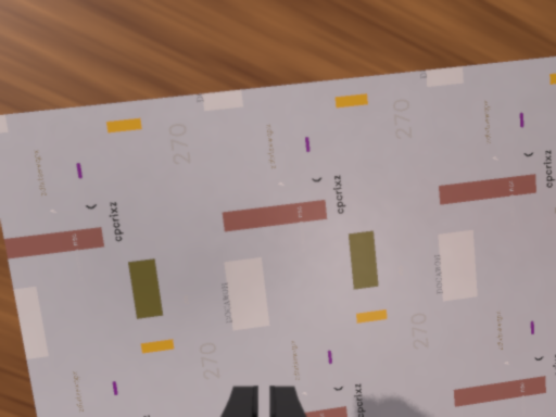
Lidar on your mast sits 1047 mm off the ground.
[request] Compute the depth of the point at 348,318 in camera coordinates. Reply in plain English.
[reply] The point at 348,318 has a depth from the camera of 215 mm.
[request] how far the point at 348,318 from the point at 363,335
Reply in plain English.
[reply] Taking depth into account, the point at 348,318 and the point at 363,335 are 11 mm apart.
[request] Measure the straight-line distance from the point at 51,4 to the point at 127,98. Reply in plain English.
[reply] Taking depth into account, the point at 51,4 and the point at 127,98 are 47 mm apart.
